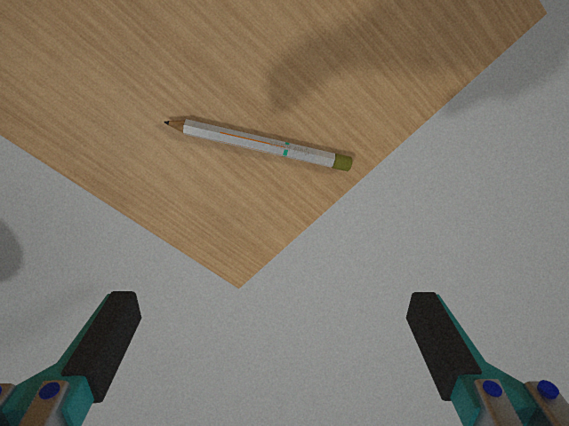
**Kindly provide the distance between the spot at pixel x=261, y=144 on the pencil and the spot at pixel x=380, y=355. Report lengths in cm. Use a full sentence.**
The spot at pixel x=261, y=144 on the pencil and the spot at pixel x=380, y=355 are 26.4 cm apart.

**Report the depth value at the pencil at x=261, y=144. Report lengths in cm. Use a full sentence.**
The depth at the pencil at x=261, y=144 is 23.9 cm.

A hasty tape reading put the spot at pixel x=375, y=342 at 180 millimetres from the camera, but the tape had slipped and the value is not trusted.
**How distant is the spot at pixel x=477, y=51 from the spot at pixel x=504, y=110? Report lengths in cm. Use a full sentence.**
As the crow flies, the spot at pixel x=504, y=110 to the spot at pixel x=477, y=51 is 4.8 cm.

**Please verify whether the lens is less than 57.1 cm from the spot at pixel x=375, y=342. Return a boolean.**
true

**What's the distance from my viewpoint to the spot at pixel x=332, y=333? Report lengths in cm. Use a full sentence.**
The distance from the camera to the spot at pixel x=332, y=333 is 35 cm.

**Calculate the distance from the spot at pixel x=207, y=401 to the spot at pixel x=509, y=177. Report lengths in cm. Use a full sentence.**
The vector from the spot at pixel x=207, y=401 to the spot at pixel x=509, y=177 has a length of 38.4 cm.

